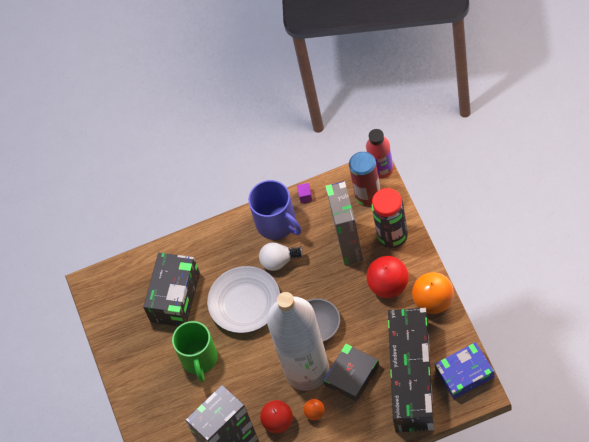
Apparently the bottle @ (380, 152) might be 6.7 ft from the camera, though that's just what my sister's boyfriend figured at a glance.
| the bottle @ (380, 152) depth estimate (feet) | 11.2 |
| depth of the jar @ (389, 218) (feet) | 10.8 |
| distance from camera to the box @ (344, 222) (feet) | 10.7 |
